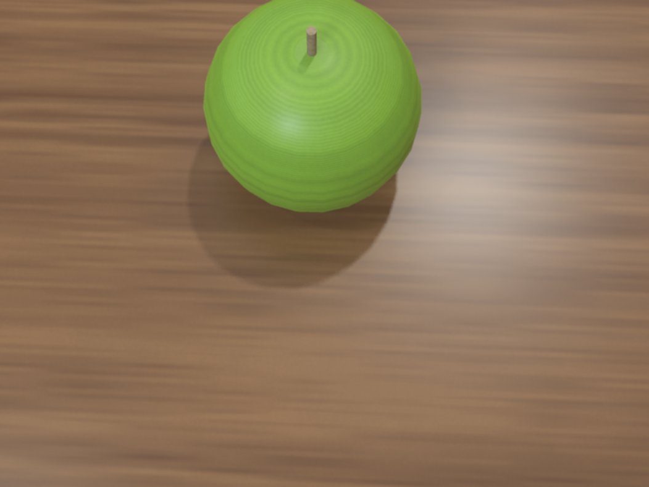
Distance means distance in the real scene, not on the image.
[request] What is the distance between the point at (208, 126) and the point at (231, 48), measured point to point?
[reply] 23 mm
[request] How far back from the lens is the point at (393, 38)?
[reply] 252 mm
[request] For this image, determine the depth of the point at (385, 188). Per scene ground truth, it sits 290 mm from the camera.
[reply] 290 mm
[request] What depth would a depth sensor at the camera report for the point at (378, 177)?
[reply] 256 mm
